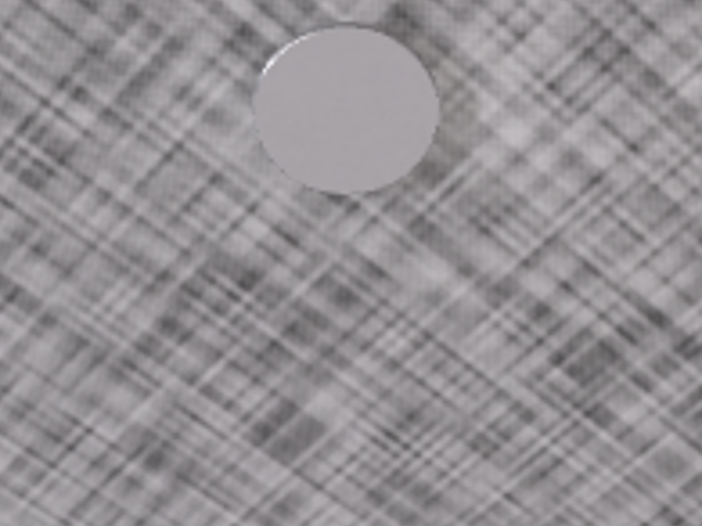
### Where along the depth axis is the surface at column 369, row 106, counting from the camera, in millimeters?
156 millimetres

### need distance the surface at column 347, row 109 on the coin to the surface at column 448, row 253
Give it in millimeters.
25 millimetres

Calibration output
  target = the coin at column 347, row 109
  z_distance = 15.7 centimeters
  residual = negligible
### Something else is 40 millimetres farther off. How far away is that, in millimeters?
197 millimetres

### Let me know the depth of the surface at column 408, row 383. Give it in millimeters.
181 millimetres

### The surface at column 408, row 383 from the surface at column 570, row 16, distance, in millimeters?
55 millimetres

